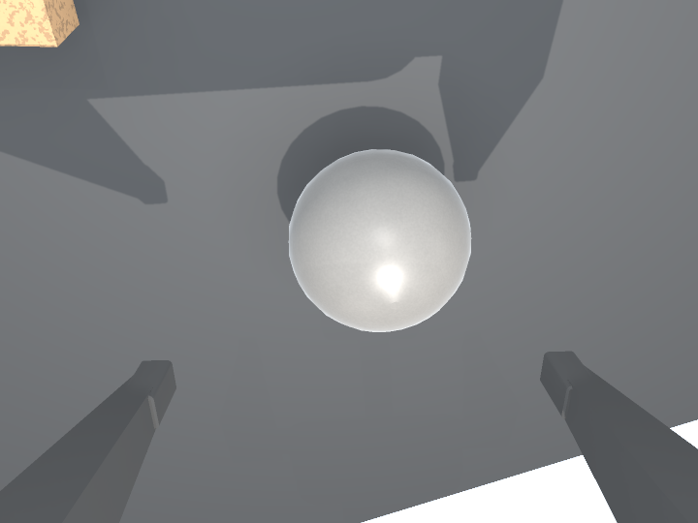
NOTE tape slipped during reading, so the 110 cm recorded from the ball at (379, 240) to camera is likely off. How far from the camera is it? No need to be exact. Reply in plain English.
The range from the camera to the ball at (379, 240) is 15 cm.
